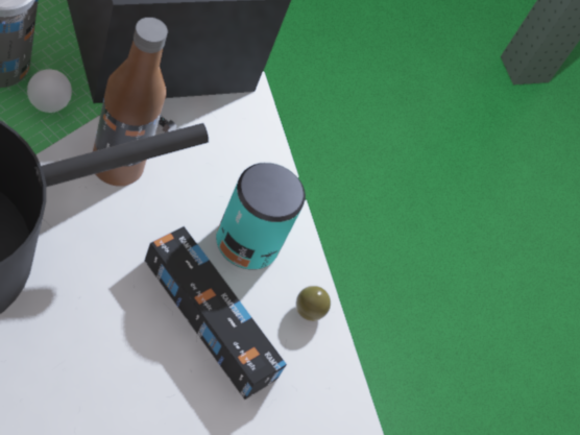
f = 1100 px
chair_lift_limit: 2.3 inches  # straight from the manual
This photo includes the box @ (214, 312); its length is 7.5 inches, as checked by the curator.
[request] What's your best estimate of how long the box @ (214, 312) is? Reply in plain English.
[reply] You said it's 7.5 inches.
